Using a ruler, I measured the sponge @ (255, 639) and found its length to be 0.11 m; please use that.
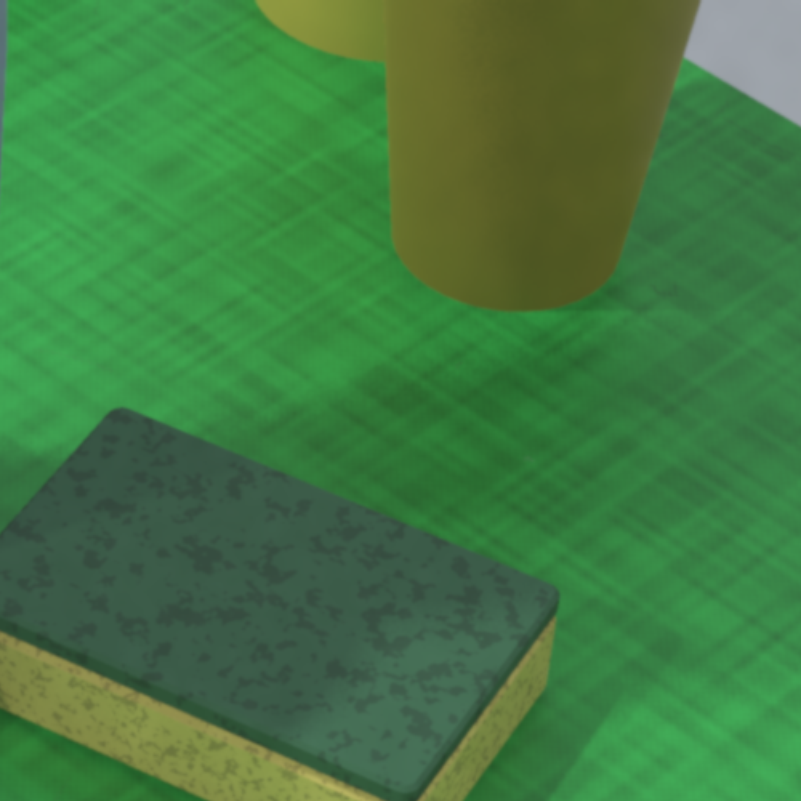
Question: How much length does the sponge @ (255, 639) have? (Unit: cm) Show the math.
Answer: Physical span = 11.0 cm, as given
Answer: 11.0 cm
